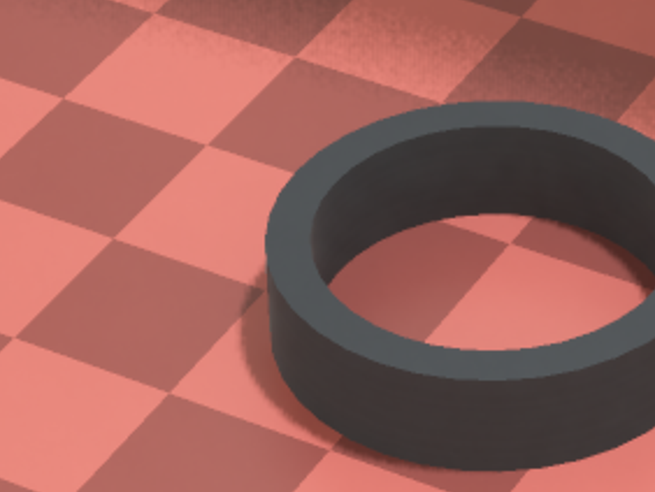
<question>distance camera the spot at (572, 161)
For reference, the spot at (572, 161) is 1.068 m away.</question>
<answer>1.068 m</answer>
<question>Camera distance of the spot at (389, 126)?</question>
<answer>Approximately 1.07 m</answer>
